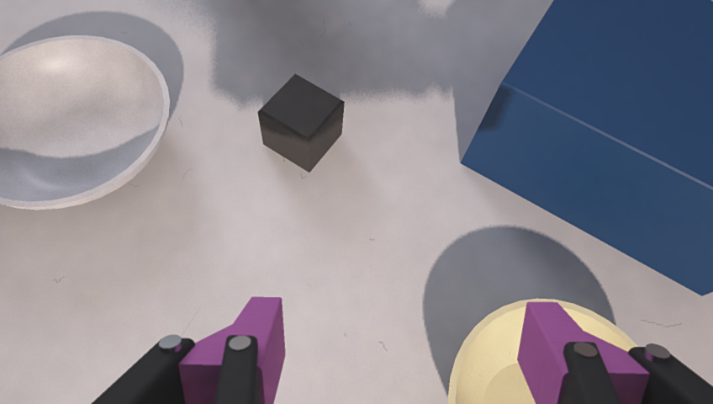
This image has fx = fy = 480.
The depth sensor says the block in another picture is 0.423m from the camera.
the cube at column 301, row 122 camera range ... 0.247m
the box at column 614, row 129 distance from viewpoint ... 0.211m
